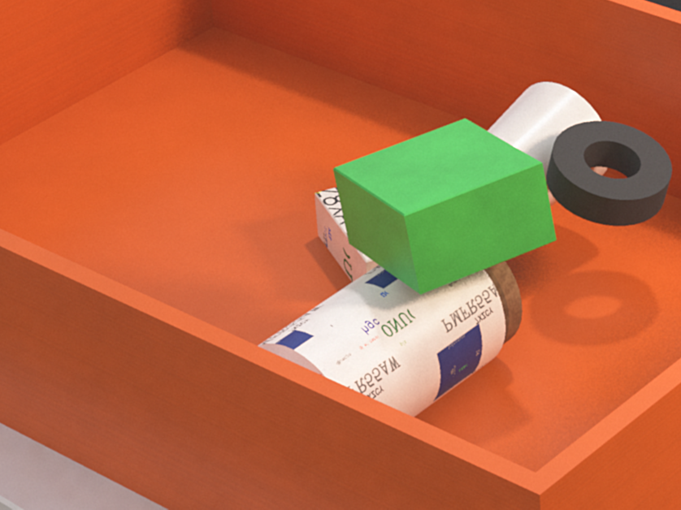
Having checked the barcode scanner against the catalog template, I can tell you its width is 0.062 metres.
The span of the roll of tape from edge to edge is 0.07 metres.
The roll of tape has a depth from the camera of 1.5 metres.
